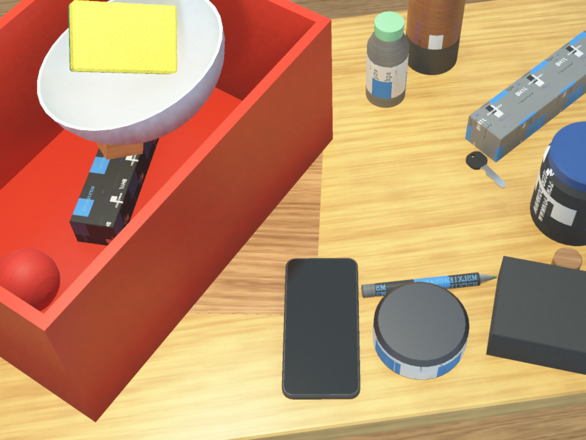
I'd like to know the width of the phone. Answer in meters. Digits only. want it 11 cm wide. 0.069
